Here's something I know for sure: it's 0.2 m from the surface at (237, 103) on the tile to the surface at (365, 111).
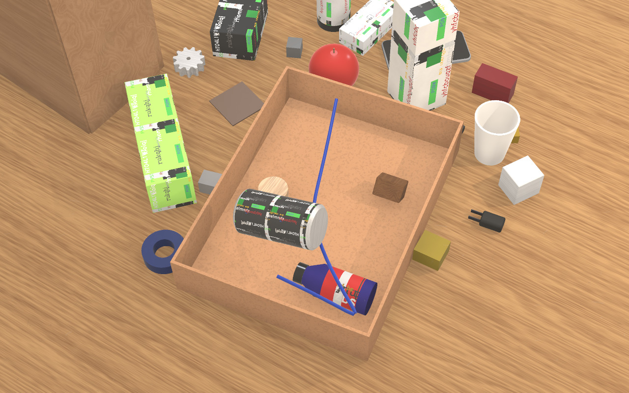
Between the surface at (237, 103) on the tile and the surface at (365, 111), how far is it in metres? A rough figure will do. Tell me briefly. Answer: From what you told me, 0.2 m.
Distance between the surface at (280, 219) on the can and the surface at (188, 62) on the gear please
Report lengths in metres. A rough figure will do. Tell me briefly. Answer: I get 0.4 m.
